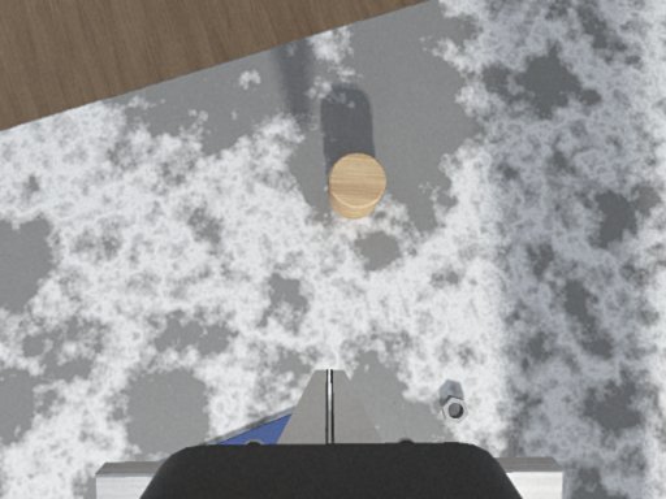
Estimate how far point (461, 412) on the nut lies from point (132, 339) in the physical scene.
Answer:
~19 cm
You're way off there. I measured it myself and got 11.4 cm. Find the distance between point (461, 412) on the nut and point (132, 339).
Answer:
11.4 cm
